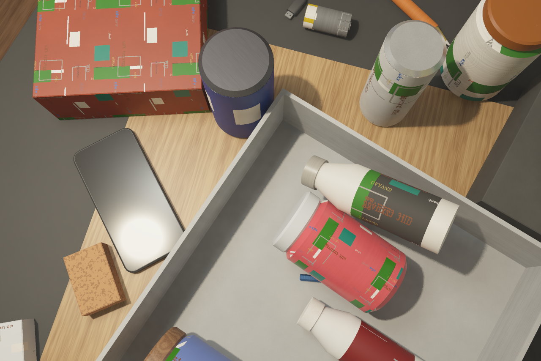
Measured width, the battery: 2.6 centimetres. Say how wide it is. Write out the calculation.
Actual size ≈ 2.6 cm, as given
So the width is 2.6 cm.
